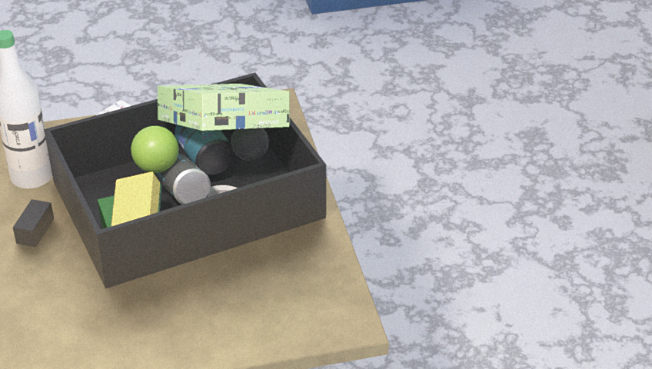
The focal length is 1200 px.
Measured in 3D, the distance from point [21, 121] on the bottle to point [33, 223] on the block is 0.6 ft.
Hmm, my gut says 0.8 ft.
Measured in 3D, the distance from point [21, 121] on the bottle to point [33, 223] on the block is 0.6 ft.
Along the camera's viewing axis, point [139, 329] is 6.2 ft out.
